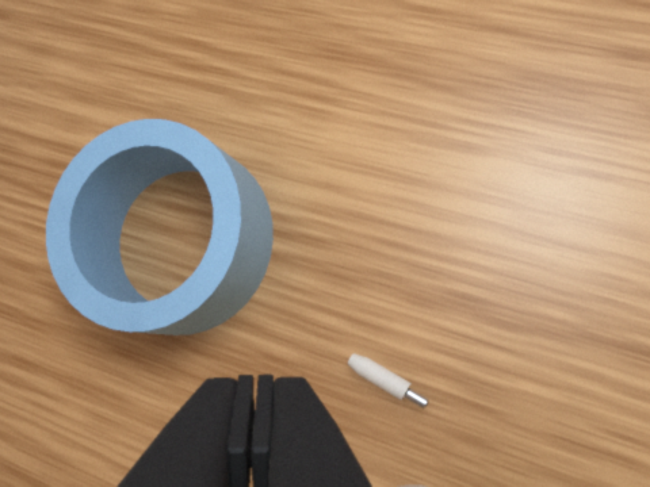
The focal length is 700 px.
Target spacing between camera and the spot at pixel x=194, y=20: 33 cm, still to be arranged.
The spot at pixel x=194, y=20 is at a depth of 39.3 cm.
